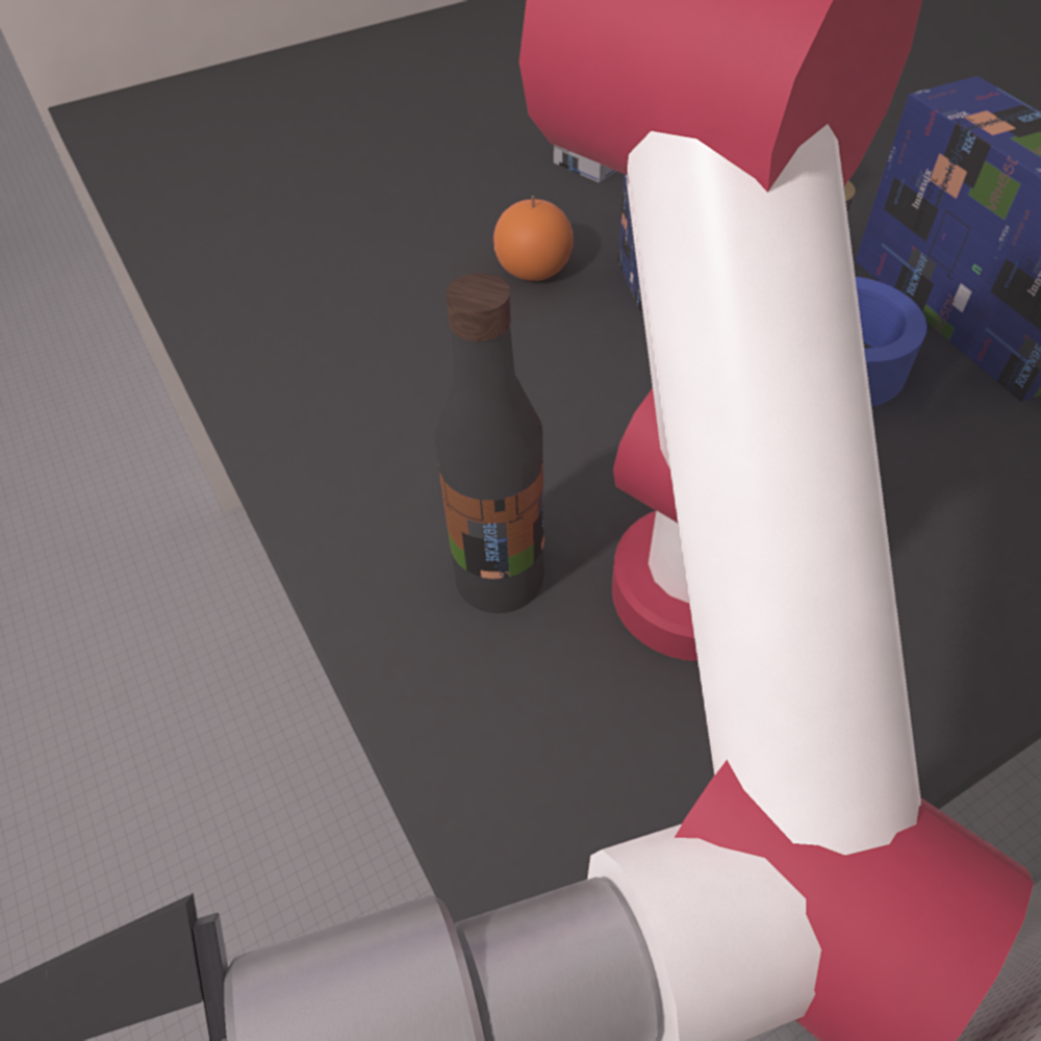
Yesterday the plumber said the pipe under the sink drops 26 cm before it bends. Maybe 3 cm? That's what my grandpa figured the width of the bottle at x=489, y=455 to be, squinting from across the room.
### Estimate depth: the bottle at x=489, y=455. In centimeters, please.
45.4cm

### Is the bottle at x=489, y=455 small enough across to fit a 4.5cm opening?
no

